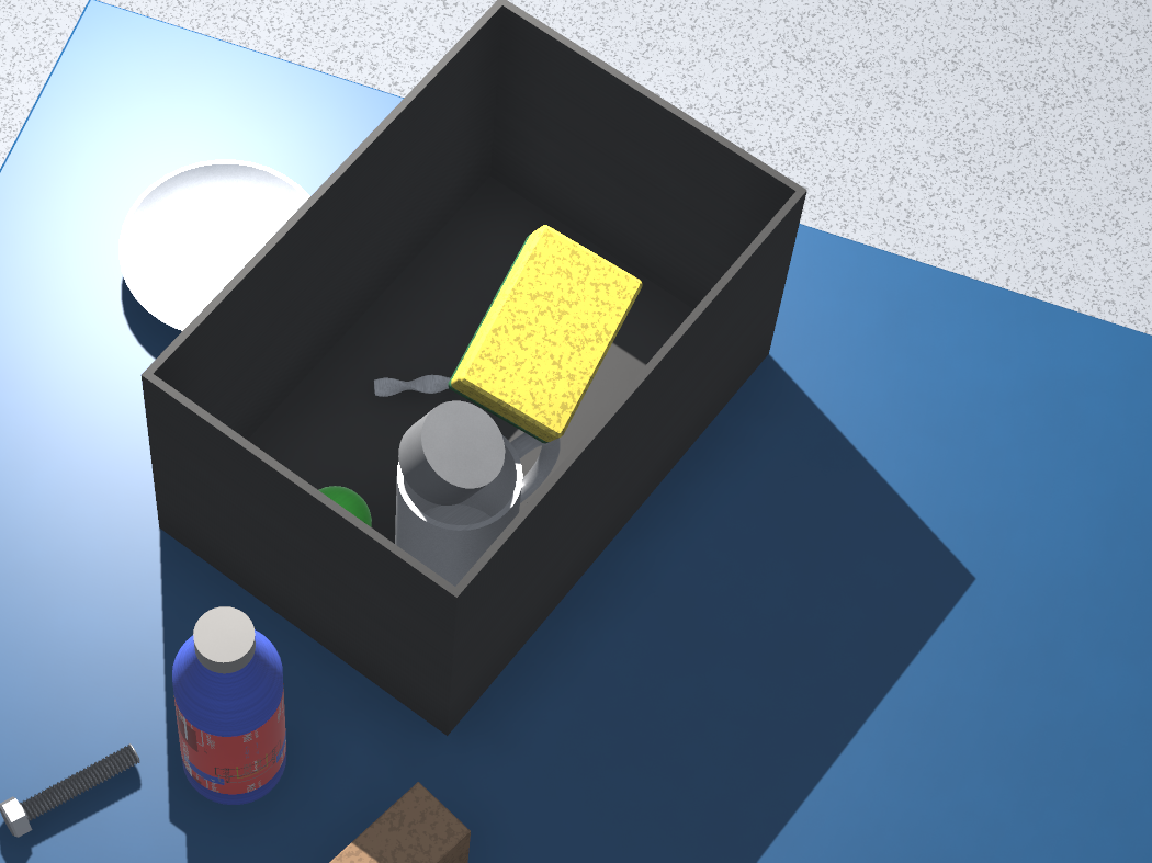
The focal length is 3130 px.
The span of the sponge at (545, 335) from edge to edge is 0.07 meters.
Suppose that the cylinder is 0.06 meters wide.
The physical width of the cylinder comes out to 0.06 meters.
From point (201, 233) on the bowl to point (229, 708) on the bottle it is 0.4 meters.
